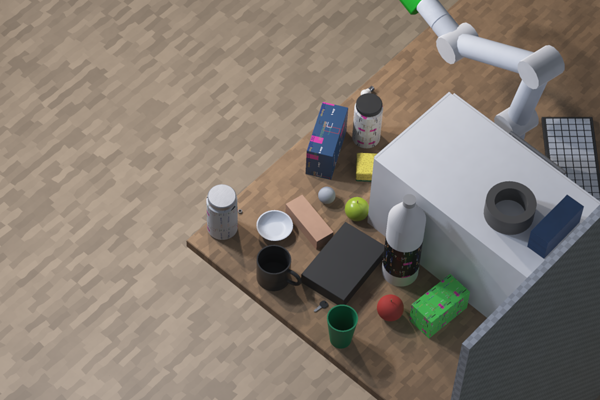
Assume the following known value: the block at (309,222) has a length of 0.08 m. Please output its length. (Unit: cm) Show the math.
Actual span ≈ 8.0 cm (as stated)
So the length is 8.0 cm.
